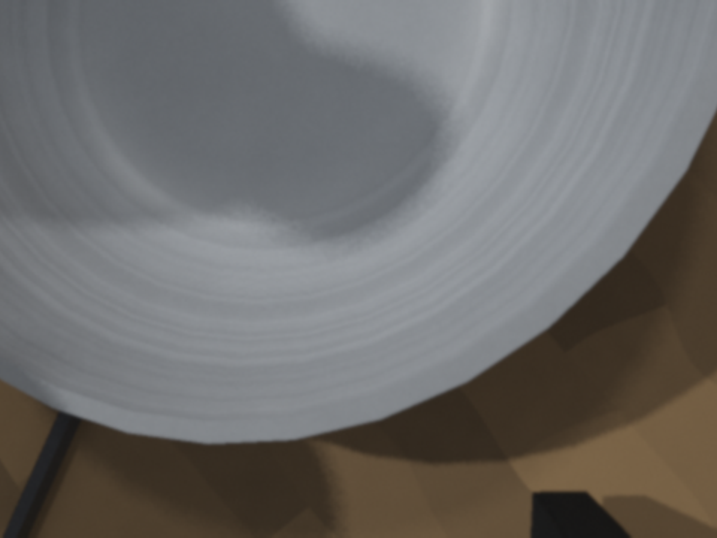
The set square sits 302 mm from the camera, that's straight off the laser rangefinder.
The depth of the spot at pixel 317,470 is 125 mm.
